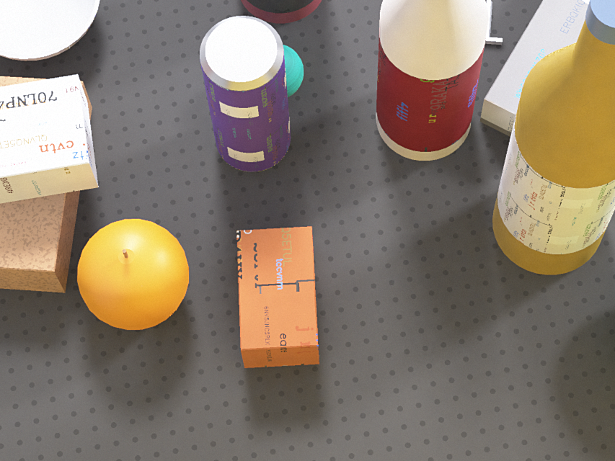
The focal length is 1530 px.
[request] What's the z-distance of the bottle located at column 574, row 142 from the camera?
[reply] 85.8 centimetres
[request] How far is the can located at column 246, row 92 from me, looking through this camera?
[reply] 95.4 centimetres
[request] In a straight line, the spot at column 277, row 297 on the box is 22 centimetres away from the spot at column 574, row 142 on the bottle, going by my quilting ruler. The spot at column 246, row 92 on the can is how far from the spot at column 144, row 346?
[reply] 18 centimetres
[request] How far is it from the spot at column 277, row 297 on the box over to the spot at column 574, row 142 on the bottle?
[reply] 22 centimetres
